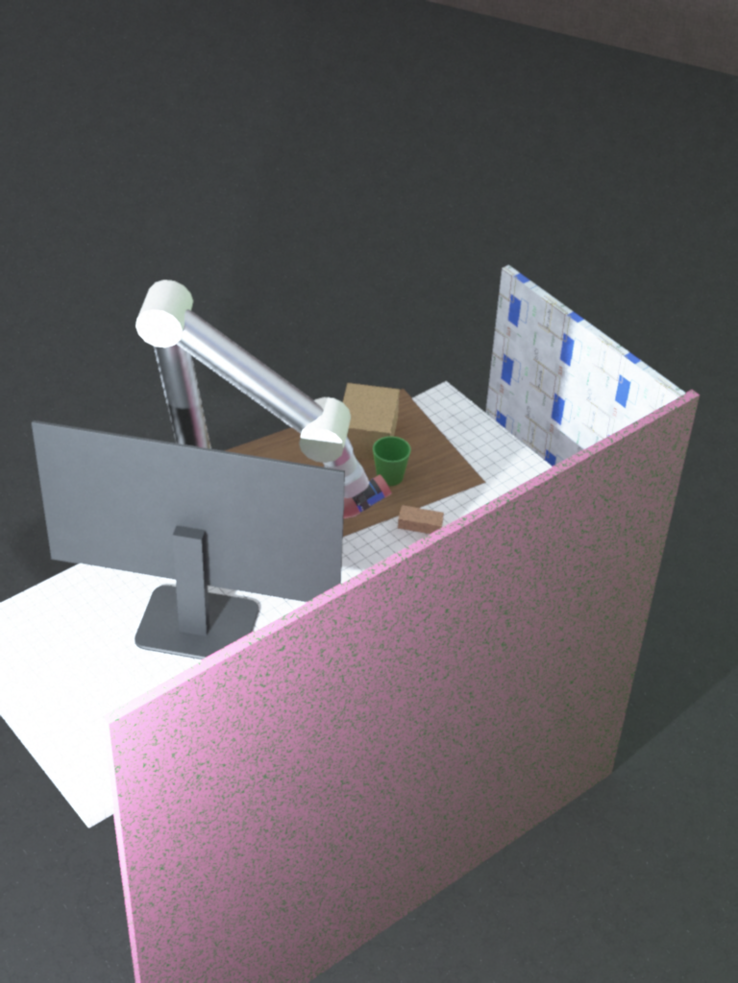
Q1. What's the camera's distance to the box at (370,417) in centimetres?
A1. approx. 353 cm

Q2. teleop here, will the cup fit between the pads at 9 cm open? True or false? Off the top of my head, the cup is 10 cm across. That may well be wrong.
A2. true

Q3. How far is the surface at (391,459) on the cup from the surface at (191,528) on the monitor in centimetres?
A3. approx. 66 cm

